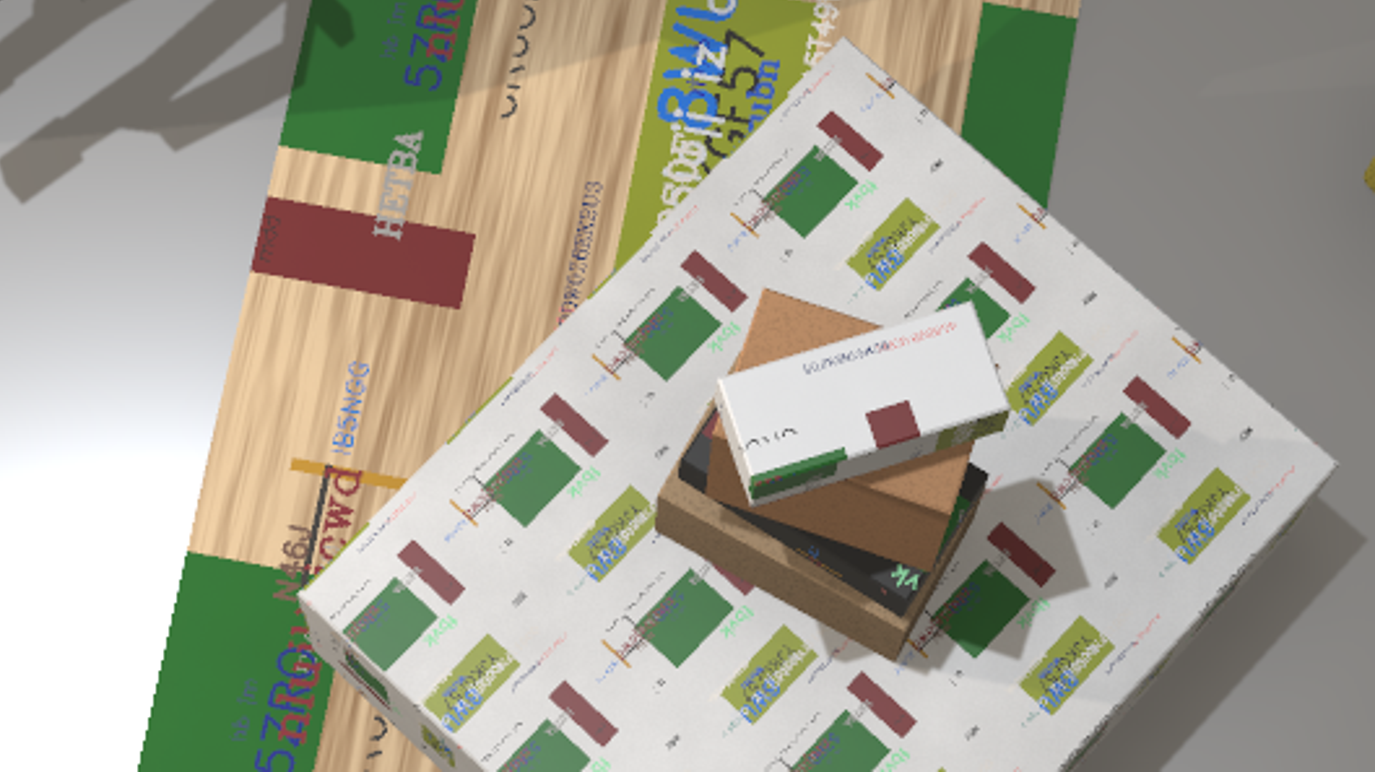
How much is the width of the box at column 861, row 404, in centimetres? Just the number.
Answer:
3.3
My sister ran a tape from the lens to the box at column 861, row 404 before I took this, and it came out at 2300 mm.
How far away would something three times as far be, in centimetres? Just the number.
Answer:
690
